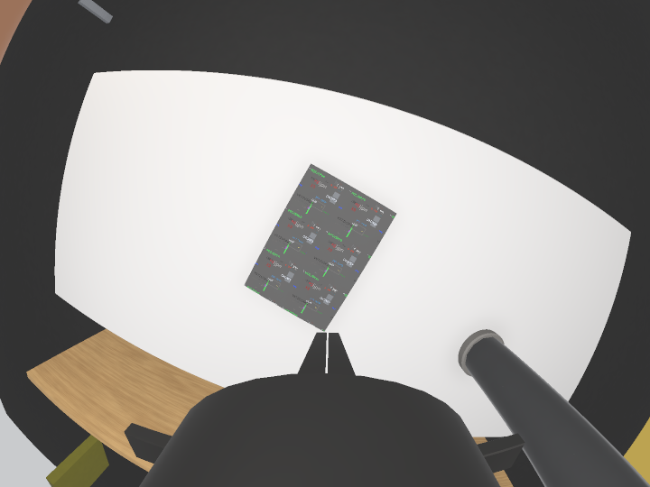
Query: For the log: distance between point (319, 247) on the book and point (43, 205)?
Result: approx 214.5 centimetres
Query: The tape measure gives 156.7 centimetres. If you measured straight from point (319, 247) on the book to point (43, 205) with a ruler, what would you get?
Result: 156.7 centimetres
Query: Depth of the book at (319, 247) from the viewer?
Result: It's 30.1 centimetres away.
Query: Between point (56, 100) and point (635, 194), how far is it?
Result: I get 299 centimetres.
